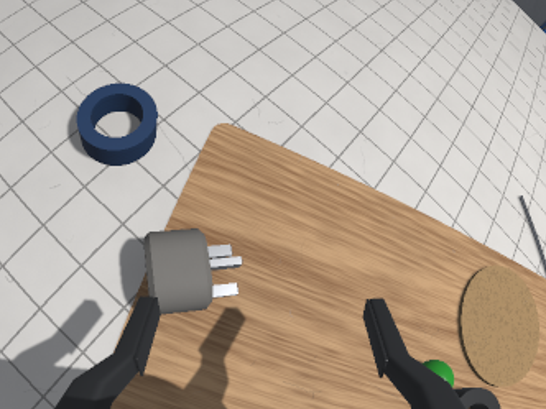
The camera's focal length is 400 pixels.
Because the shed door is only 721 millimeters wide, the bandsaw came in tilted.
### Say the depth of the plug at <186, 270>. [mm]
182 millimeters

